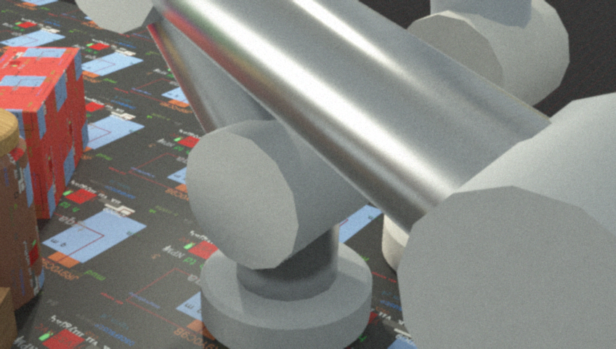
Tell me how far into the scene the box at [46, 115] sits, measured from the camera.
719 mm
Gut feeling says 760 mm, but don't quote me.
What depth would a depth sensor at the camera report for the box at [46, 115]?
719 mm
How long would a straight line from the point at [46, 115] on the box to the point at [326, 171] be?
305 mm
